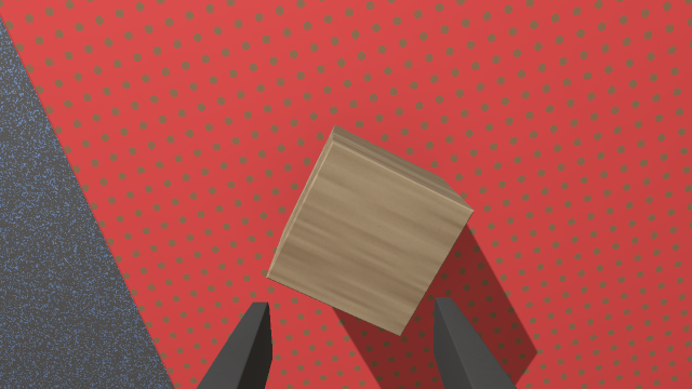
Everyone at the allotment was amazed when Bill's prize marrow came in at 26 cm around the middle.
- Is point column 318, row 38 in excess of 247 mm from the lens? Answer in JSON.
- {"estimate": false}
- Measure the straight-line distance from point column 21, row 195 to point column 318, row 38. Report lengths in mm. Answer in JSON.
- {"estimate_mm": 1224}
